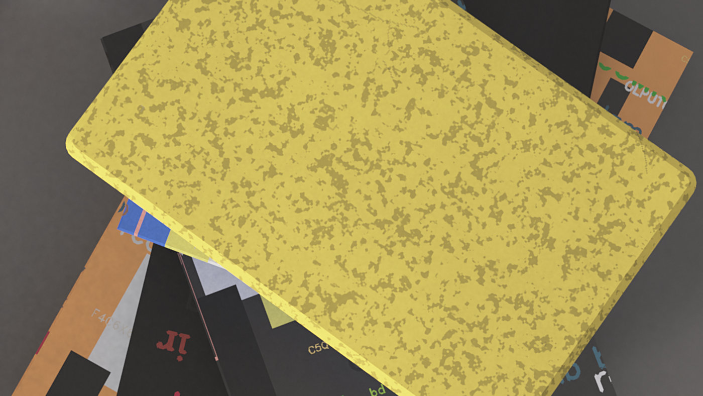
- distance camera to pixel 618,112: 44 centimeters
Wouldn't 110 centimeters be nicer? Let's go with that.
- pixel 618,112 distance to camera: 44 centimeters
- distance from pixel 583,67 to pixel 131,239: 18 centimeters
